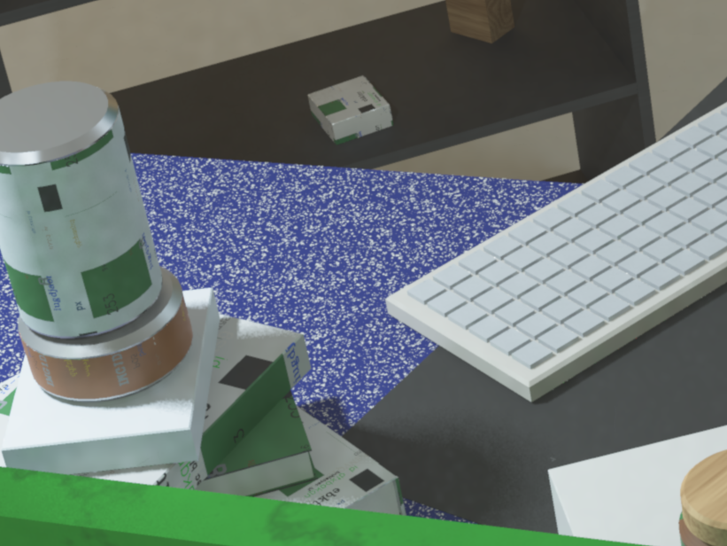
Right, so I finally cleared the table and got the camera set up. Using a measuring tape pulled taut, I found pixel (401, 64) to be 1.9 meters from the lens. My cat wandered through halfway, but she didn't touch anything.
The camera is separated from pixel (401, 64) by 1.9 meters.
